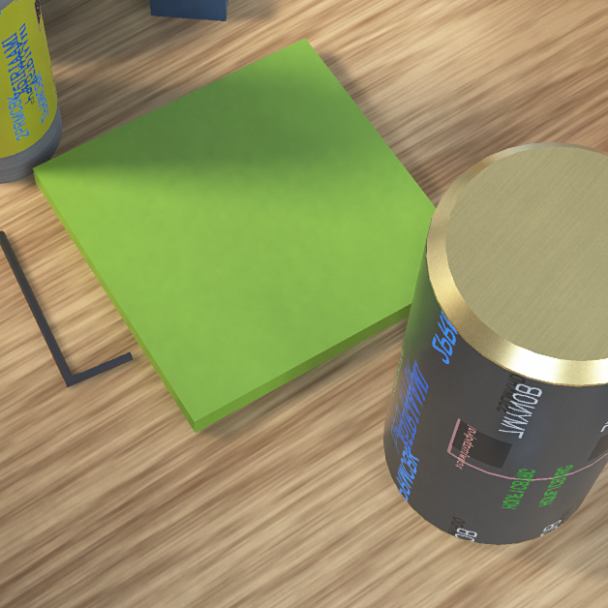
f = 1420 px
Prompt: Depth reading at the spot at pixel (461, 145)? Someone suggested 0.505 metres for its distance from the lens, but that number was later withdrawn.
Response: 0.494 metres

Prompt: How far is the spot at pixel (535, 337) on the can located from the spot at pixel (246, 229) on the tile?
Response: 0.163 metres

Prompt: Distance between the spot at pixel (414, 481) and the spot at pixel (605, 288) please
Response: 0.105 metres

